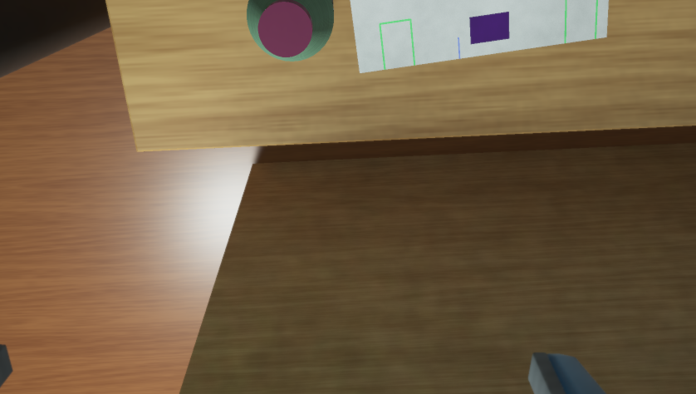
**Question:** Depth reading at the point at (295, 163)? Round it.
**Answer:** 127 cm or so.

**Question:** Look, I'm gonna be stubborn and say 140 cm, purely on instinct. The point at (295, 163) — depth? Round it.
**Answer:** Looks like 127 cm.

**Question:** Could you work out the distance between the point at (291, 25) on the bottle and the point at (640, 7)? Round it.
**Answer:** roughly 32 cm

